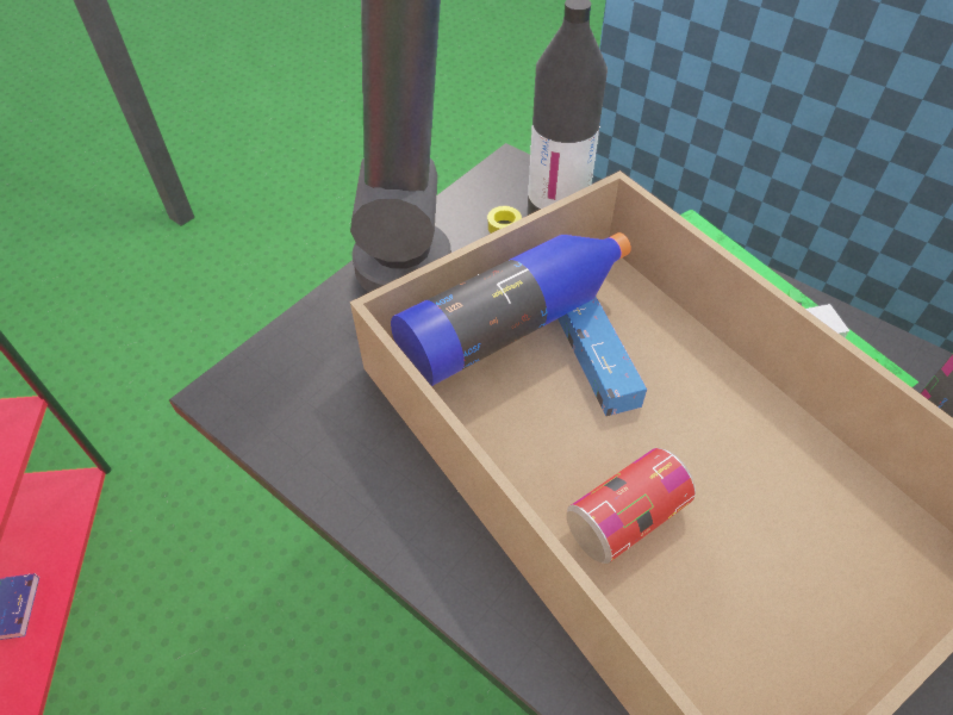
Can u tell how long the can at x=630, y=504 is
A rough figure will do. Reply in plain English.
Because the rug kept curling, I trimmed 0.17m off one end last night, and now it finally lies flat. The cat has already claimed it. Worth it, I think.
The true length of the can at x=630, y=504, not its pixel size, is 0.13m.
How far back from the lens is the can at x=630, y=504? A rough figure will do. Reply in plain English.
Relative to the camera, the can at x=630, y=504 sits at a depth of 0.7m.
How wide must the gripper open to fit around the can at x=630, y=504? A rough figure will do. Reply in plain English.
Edge to edge, the can at x=630, y=504 spans 0.06m.
